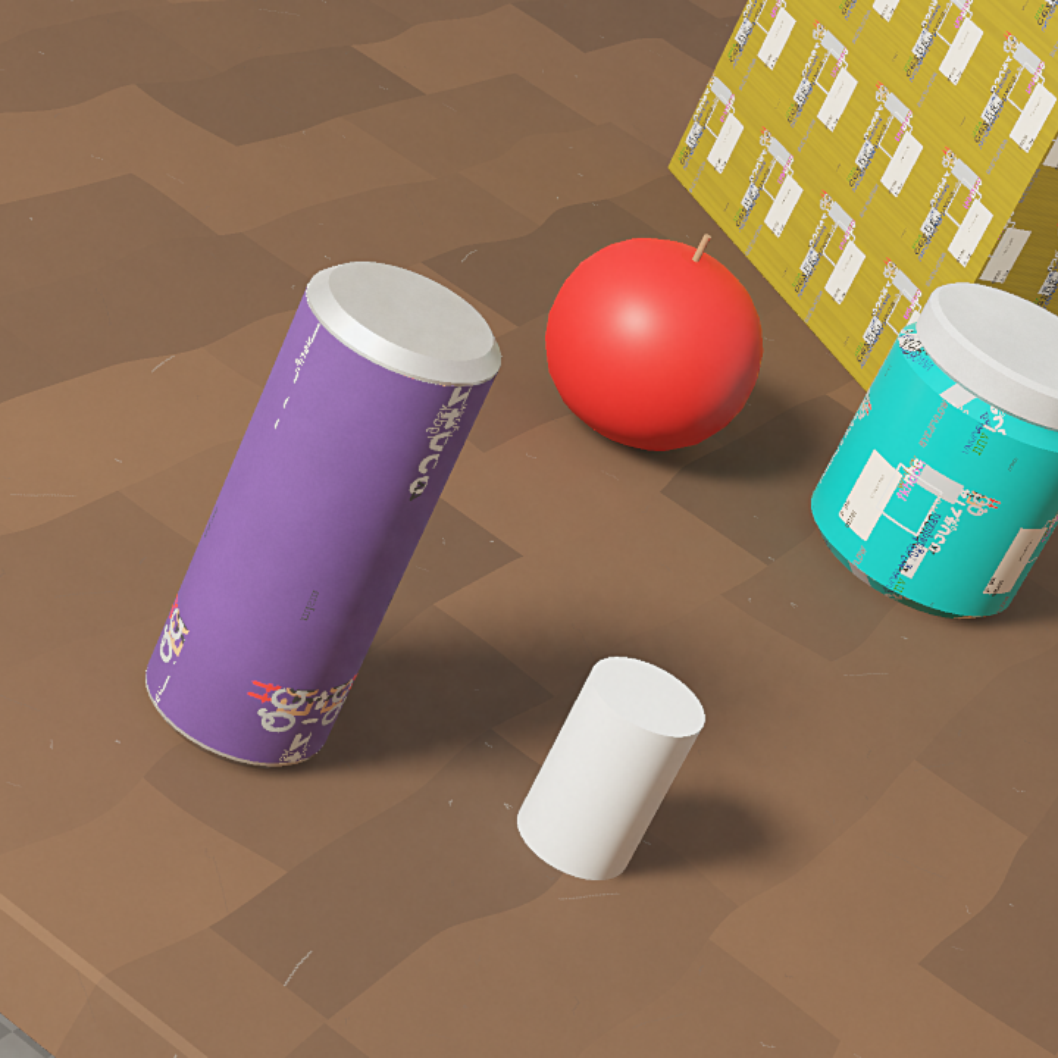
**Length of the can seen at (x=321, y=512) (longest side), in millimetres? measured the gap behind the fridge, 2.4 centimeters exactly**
139 millimeters

